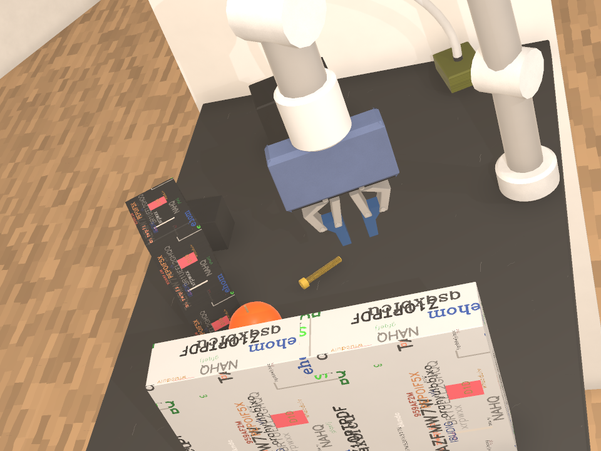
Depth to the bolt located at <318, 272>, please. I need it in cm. About 112 centimeters
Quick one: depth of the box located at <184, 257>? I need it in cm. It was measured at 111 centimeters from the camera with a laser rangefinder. 111 centimeters
